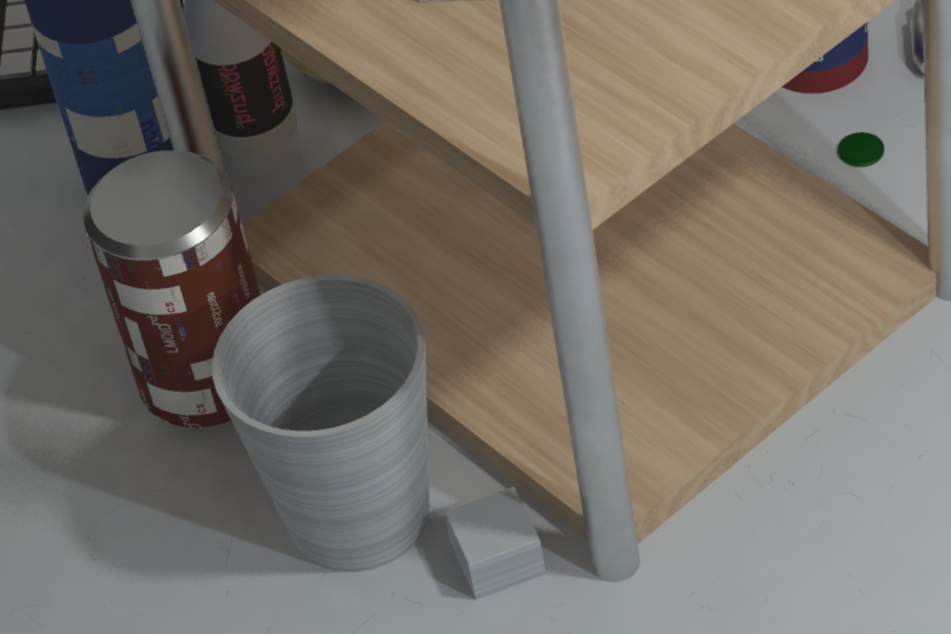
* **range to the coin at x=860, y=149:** 1.39 m.
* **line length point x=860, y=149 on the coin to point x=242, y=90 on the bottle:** 0.3 m.
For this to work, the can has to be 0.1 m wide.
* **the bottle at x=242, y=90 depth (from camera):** 1.38 m.
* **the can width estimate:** 0.06 m.
